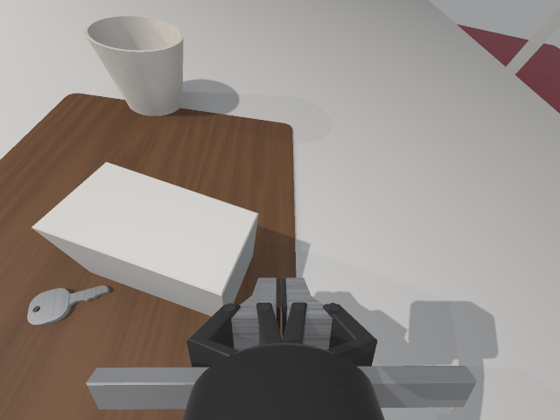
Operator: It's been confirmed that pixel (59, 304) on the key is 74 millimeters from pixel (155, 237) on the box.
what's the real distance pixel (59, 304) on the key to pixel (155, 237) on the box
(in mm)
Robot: Straight line: 74 millimeters.
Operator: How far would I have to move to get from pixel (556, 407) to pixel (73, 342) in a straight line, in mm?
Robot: Straight line: 262 millimeters.
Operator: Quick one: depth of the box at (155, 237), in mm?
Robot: Depth: 101 millimeters.
